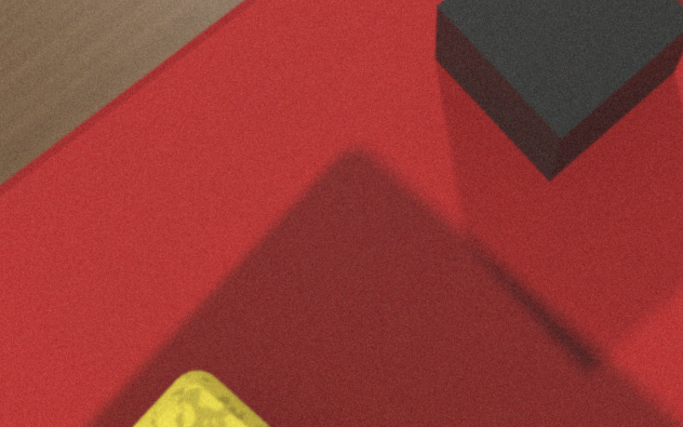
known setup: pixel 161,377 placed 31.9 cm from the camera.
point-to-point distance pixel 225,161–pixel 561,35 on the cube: 5.9 cm
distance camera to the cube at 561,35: 30.1 cm
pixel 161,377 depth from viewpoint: 31.9 cm
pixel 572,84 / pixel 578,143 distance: 1.6 cm
